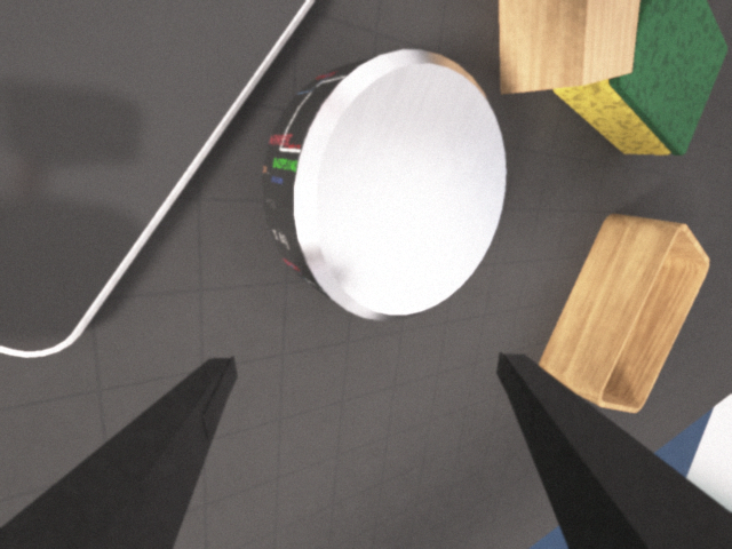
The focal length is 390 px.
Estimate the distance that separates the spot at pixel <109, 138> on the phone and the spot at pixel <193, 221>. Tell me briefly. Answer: My estimate is 3.1 centimeters.
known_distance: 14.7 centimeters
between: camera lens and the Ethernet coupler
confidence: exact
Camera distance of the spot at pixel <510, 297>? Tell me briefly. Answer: Somewhere near 22.5 centimeters.
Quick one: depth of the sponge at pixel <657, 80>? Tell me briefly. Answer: Its depth is about 18.2 centimeters.
